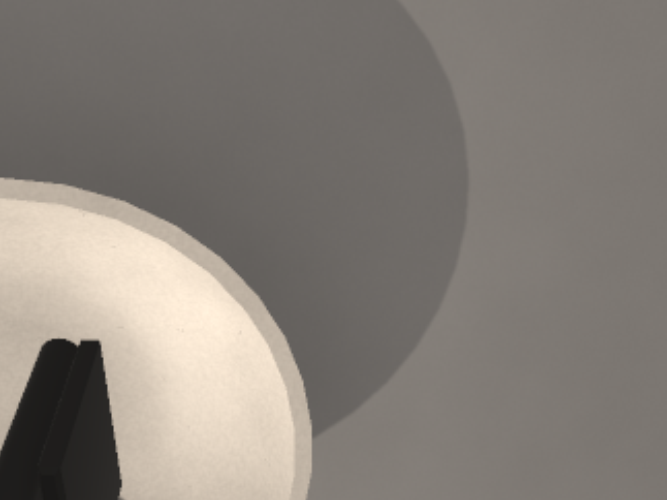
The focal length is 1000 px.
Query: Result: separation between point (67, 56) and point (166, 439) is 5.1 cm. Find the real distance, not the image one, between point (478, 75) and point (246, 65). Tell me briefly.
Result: 3.1 cm
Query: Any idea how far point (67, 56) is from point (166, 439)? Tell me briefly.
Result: Straight line: 5.1 cm.
